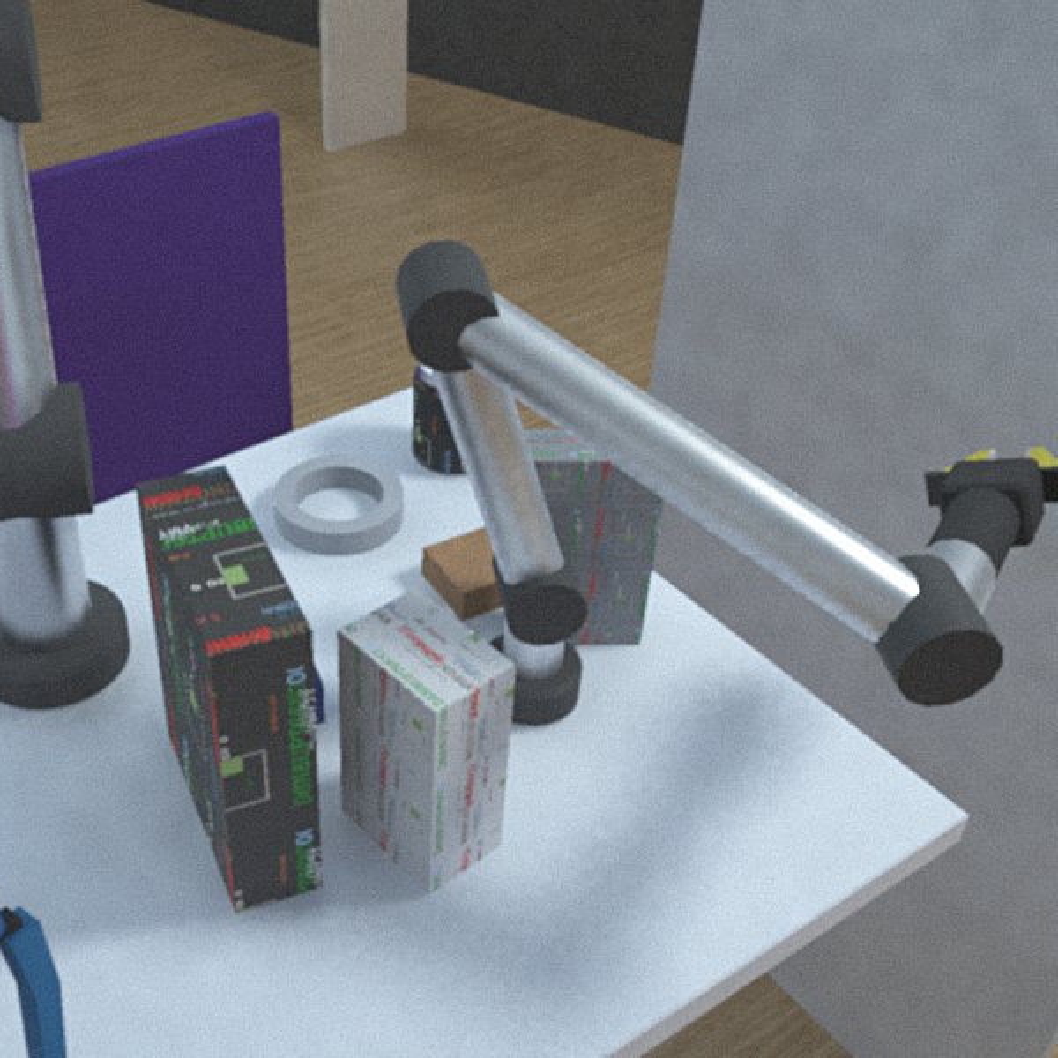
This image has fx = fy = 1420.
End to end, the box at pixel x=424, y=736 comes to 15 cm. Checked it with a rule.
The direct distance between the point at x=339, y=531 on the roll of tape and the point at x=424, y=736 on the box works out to 28.5 cm.
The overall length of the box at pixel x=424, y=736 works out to 15 cm.
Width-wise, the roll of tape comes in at 8.6 cm.
